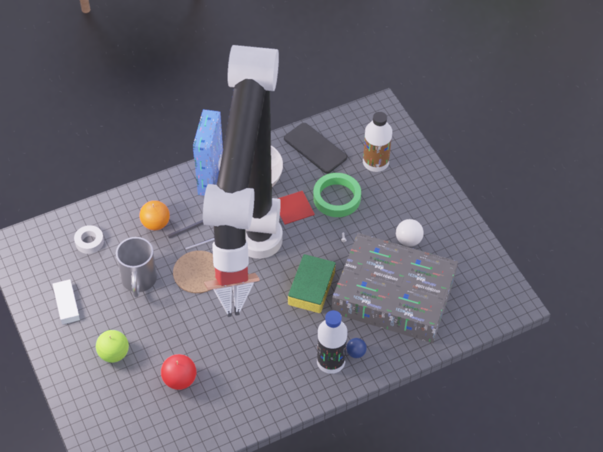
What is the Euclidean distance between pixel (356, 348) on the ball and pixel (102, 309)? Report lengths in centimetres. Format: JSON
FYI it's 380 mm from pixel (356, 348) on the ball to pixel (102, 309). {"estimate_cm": 38}
